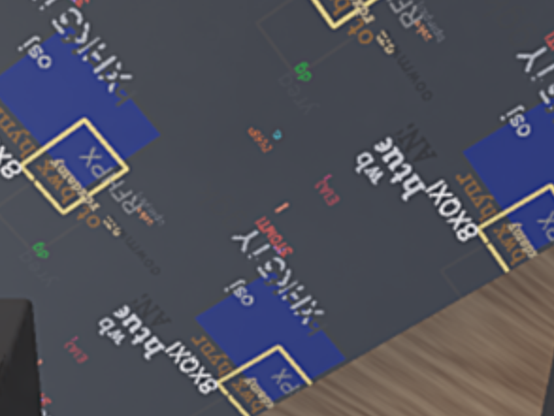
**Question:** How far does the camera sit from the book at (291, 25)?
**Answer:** 0.17m

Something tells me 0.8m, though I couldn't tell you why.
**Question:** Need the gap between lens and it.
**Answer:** 0.17m

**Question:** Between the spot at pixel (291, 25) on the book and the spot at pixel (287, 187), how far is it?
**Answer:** 0.04m

